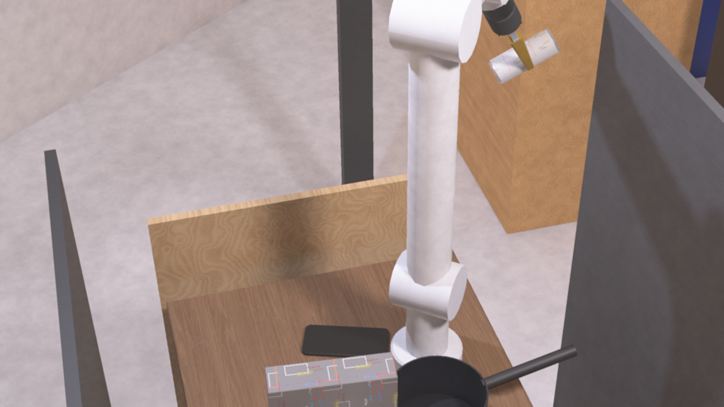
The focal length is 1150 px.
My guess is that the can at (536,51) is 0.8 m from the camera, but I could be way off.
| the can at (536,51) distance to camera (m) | 2.24 |
